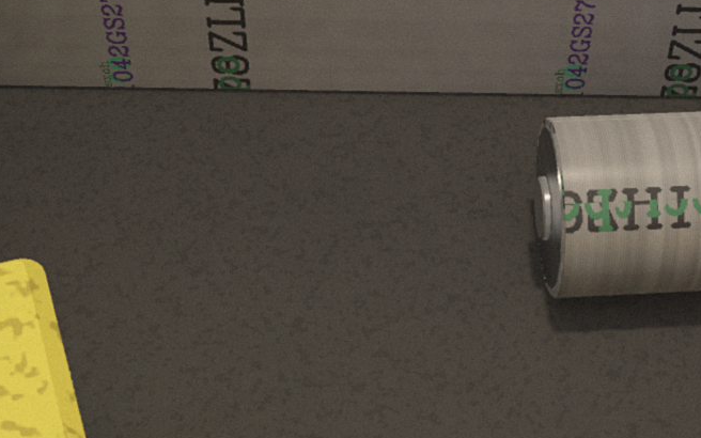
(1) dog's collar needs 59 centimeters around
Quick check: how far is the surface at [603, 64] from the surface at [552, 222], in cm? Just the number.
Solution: 4
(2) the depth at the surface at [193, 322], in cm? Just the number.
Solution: 23
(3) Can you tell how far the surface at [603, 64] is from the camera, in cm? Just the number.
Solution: 25
